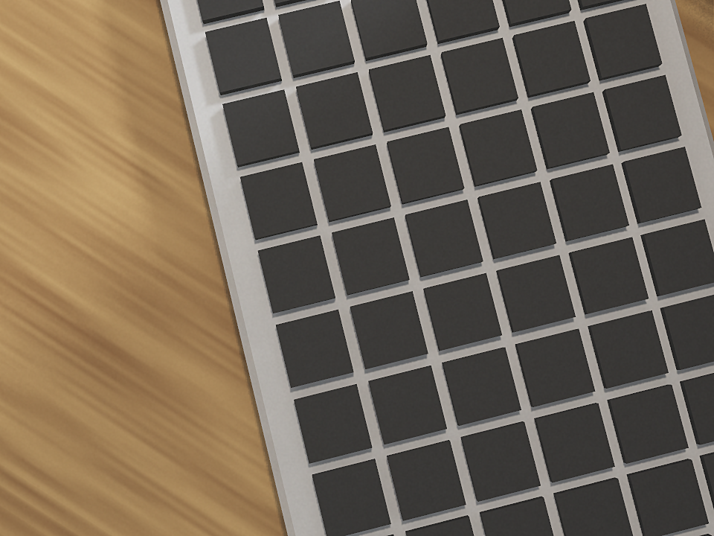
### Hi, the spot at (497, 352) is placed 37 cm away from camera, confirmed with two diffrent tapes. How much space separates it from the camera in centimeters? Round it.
37

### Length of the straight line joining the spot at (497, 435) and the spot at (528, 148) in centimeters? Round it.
10

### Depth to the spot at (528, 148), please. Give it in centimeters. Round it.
38

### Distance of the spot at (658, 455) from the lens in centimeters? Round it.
37

